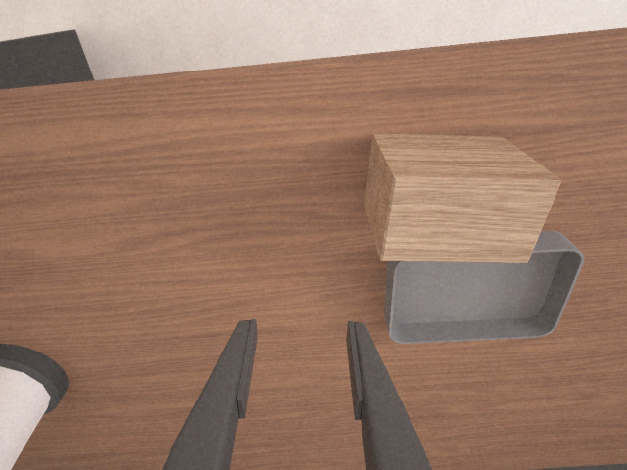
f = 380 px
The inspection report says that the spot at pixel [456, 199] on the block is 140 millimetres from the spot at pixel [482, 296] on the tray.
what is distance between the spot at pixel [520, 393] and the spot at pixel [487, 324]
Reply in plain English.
113 millimetres
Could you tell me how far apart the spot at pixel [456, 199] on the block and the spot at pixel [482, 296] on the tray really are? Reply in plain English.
Straight line: 140 millimetres.
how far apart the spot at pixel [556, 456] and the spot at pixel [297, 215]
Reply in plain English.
I get 406 millimetres.
